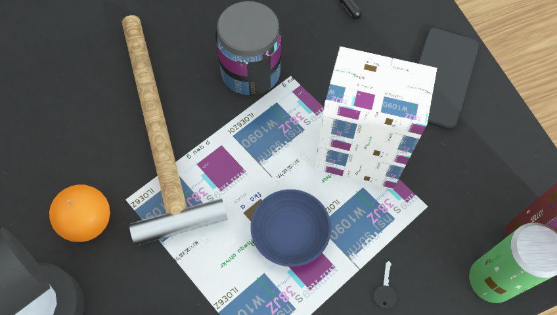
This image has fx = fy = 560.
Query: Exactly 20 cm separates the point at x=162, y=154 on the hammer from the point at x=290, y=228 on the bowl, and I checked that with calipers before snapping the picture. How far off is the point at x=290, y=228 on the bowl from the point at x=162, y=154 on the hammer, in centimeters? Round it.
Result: 20
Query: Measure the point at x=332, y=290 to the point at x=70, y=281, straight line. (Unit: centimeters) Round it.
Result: 32
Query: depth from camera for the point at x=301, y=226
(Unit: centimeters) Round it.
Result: 75
